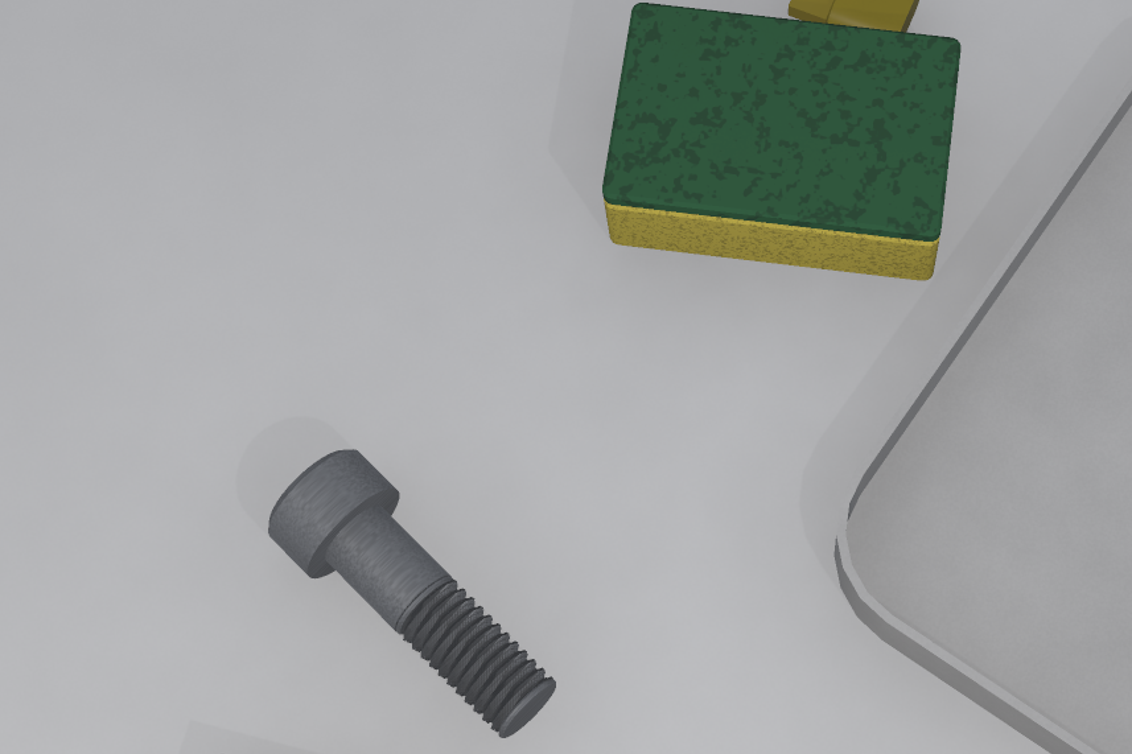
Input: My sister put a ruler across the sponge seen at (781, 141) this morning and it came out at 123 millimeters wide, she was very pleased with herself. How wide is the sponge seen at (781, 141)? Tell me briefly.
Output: The sponge seen at (781, 141) measures 123 millimeters across.
